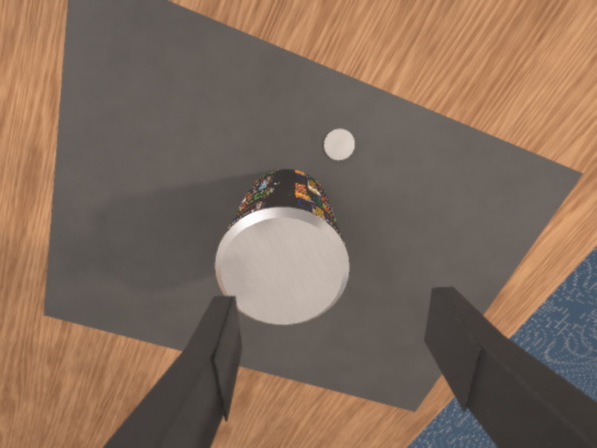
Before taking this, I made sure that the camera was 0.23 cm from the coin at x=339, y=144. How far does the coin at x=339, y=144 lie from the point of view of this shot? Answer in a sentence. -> 0.23 cm can't be right. It looks like about 24.4 cm.
